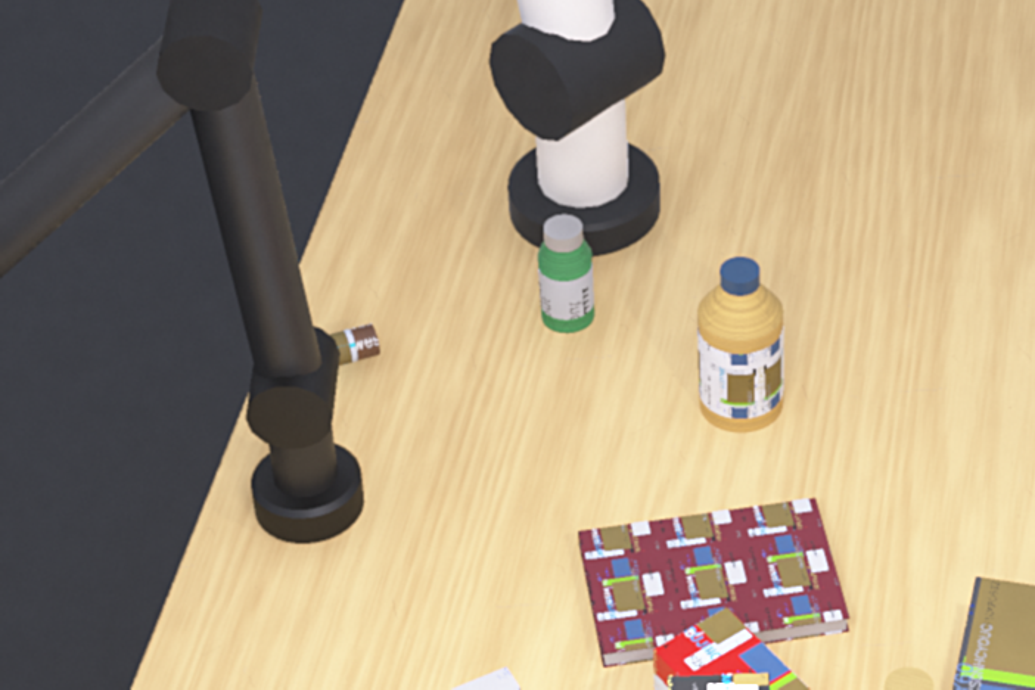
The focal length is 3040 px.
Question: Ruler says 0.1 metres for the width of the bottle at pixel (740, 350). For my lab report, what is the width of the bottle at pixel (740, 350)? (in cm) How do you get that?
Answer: True size = 10.0 cm (given)
Answer: 10.0 cm
